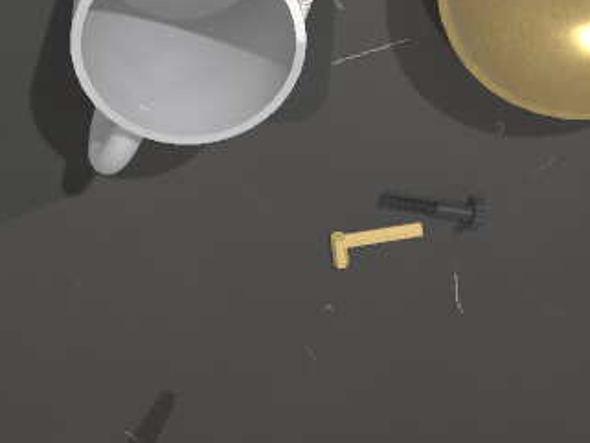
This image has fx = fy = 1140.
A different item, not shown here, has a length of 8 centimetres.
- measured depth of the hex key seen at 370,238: 49 centimetres
